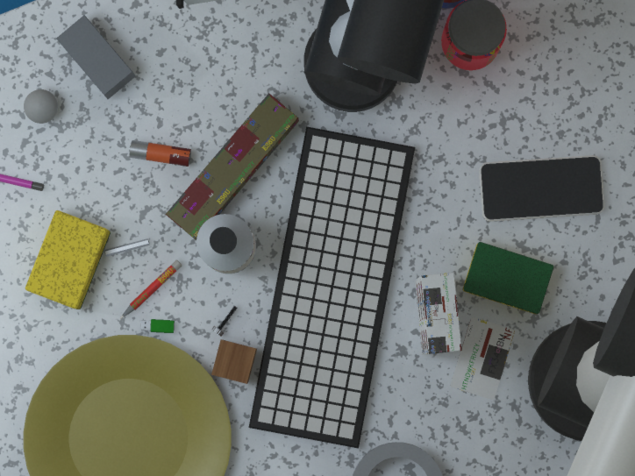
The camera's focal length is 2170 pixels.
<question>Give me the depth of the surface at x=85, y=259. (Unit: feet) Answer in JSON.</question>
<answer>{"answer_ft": 8.2}</answer>
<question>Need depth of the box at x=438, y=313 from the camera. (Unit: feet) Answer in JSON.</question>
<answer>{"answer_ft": 7.8}</answer>
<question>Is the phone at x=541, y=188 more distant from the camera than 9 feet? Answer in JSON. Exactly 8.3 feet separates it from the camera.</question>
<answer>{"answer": false}</answer>
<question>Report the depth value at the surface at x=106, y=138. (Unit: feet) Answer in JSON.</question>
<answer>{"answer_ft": 8.3}</answer>
